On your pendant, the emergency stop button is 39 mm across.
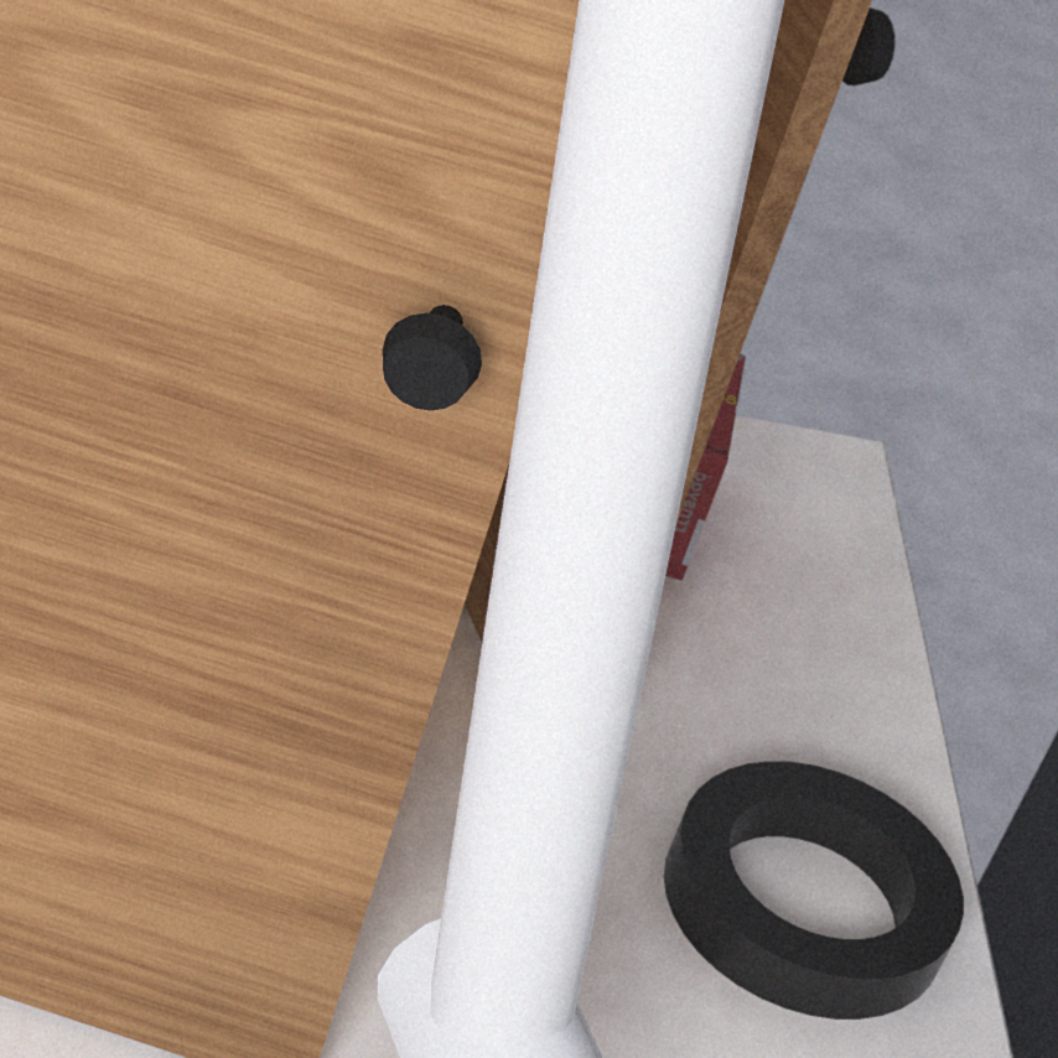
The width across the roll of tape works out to 113 mm.
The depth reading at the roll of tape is 1061 mm.
